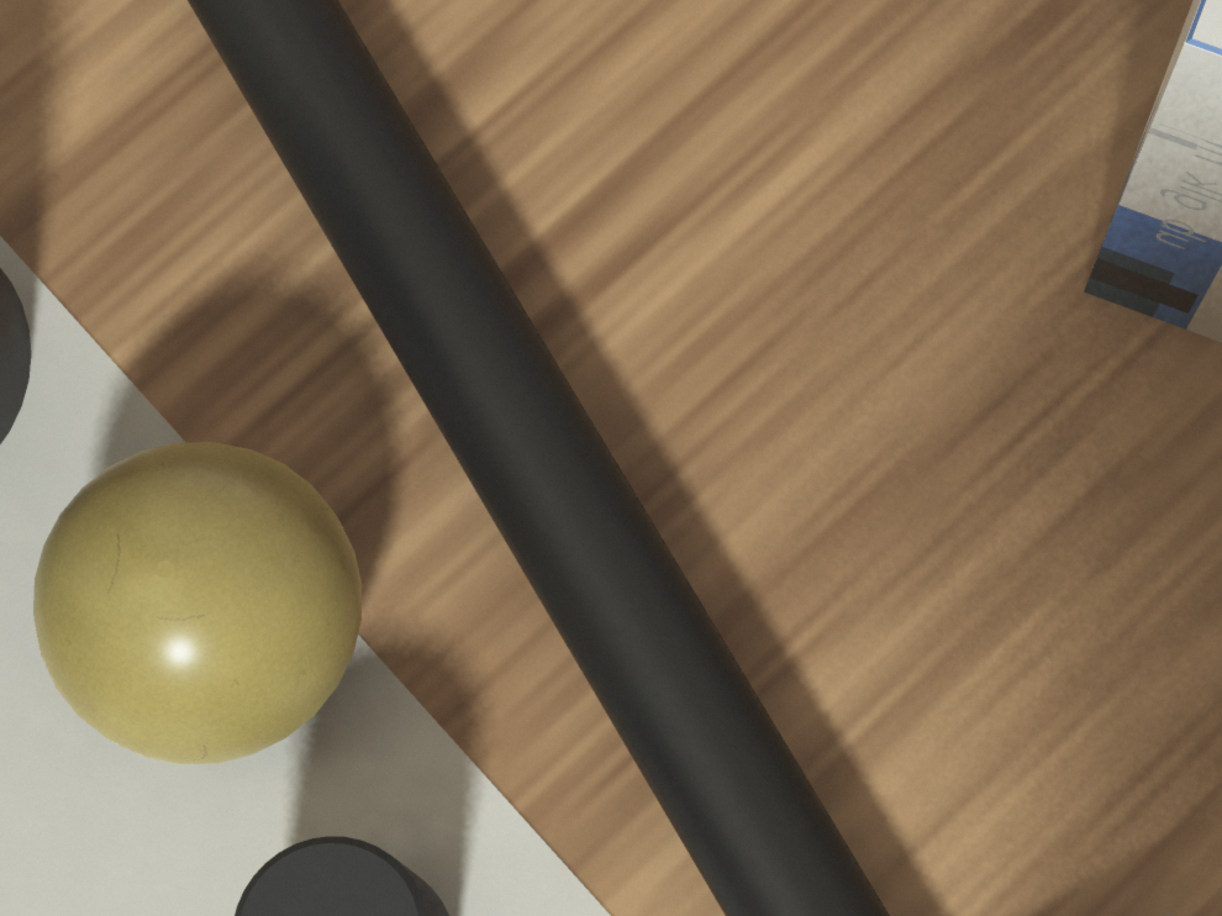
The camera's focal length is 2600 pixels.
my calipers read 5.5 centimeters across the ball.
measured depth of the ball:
43 centimeters.
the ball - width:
5.5 centimeters.
